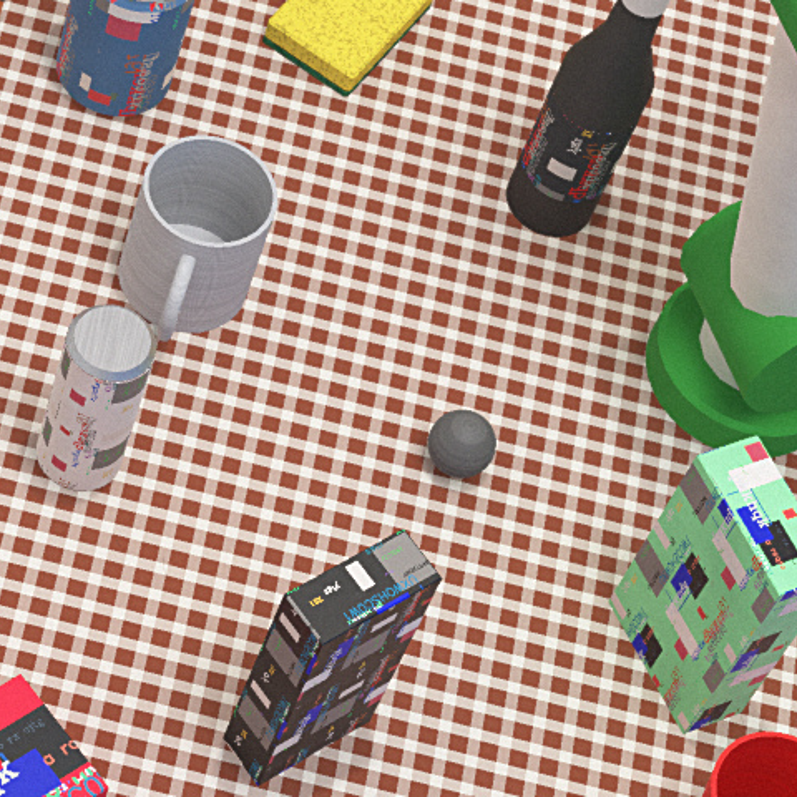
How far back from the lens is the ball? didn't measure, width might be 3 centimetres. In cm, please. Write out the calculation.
Real size ≈ 4.1 cm
Endpoints: (429, 444), (495, 444)
Apparent size = 495 − 429 = 66 px
Focal length ≈ 3190 px
Distance = focal length × real size / apparent size = 3190 × 4.1 / 66 = 198.2 cm
